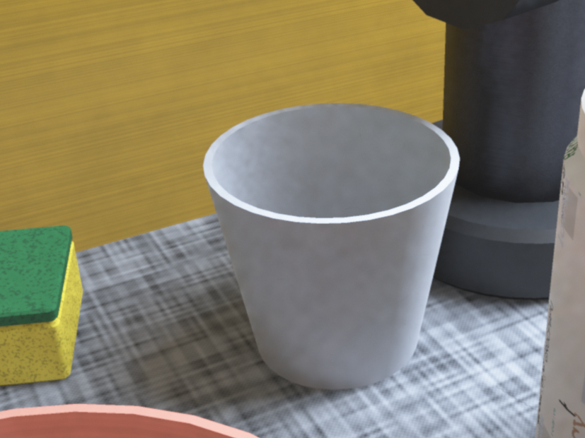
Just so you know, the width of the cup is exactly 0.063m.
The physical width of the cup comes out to 0.063m.
